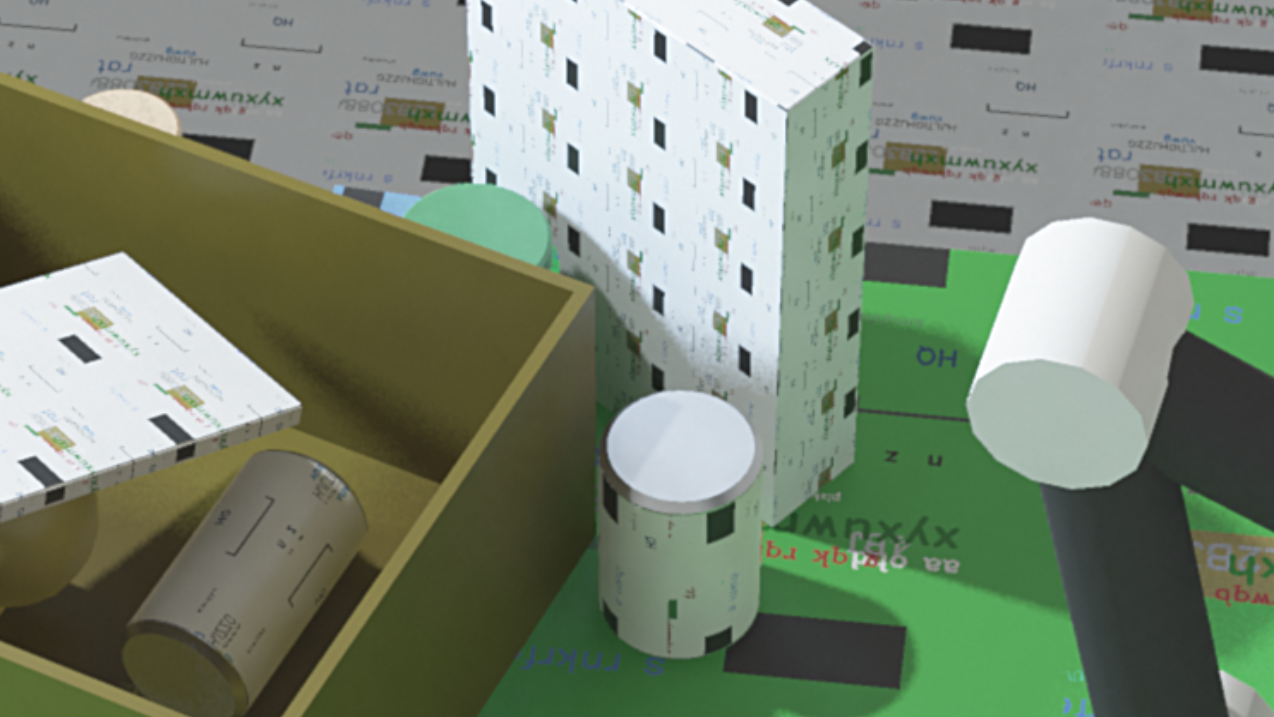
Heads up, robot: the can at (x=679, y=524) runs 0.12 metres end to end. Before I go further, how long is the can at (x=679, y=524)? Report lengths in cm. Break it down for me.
Physical size = 12.0 cm, as given
So the length is 12.0 cm.
